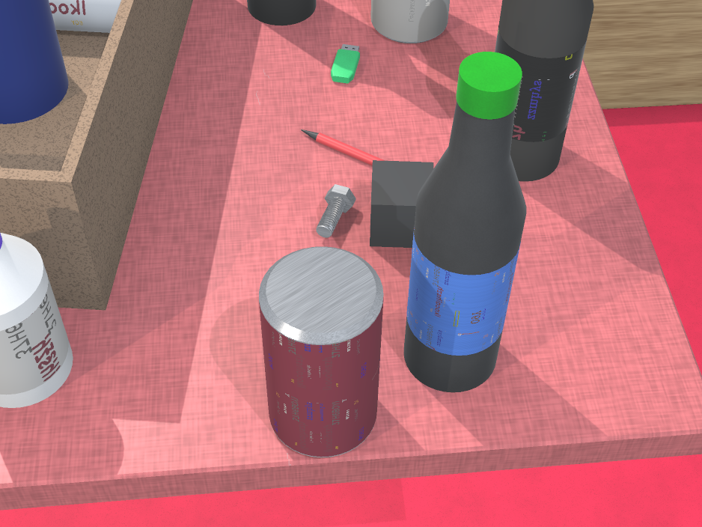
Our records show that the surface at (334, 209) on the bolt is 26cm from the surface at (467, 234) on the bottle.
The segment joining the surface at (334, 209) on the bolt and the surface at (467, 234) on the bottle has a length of 26cm.
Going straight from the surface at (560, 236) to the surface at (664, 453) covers 21.5cm.
